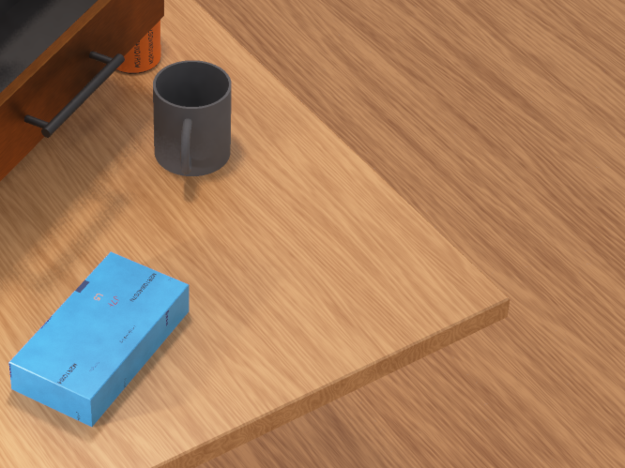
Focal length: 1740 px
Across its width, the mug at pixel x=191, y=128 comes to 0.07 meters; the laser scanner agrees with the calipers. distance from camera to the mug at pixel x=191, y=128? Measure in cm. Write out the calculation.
Actual size ≈ 7.0 cm (given)
Edge pixels: (154, 118), (230, 118)
Size in pixels = 230 - 154 = 76 px
Distance from the camera = focal length · actual size / size in pixels = 1740 · 7.0 / 76 = 160.3 cm
